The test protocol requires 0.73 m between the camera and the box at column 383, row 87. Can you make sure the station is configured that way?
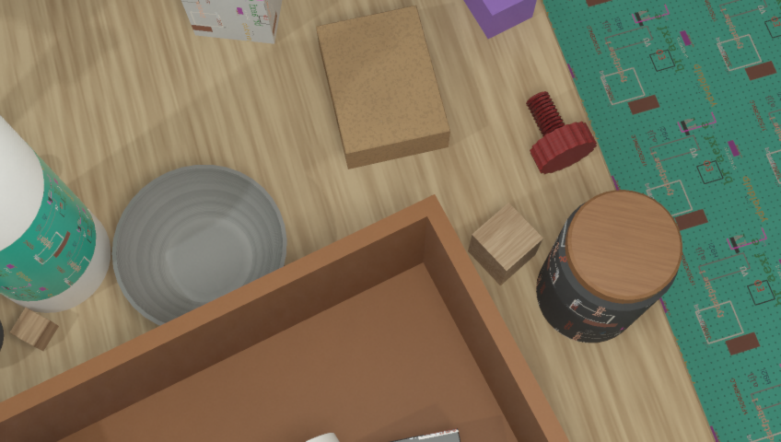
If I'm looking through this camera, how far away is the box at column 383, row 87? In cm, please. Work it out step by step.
True size ≈ 8.1 cm
Edge pixels: (332, 98), (434, 74)
Size in pixels = √((434 − 332)² + (98 − 74)²) = 105 px
Focal length ≈ 1020 px
Depth = focal length × true size ÷ size in pixels = 1020 × 8.1 ÷ 105 = 78.7 cm
